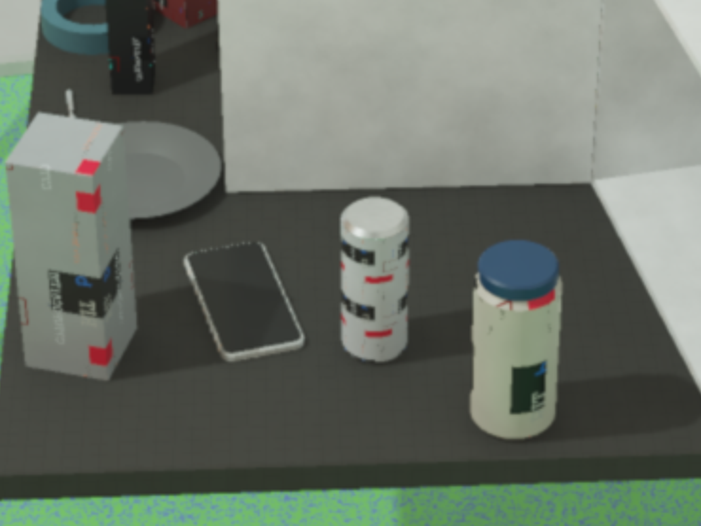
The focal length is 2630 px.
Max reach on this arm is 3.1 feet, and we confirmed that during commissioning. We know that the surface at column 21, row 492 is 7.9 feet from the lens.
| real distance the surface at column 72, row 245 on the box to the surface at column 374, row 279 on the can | 0.9 feet |
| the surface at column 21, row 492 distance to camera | 7.9 feet |
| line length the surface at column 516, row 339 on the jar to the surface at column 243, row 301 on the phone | 1.1 feet |
